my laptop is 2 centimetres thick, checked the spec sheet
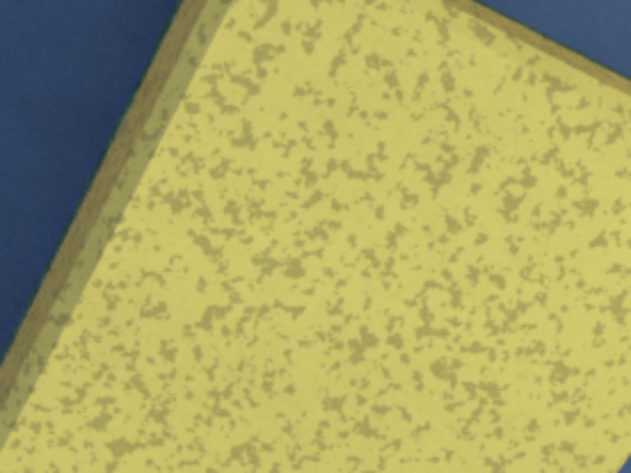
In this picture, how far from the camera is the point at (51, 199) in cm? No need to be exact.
15 centimetres
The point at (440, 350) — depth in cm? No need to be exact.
13 centimetres
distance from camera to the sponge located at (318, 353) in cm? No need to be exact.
13 centimetres
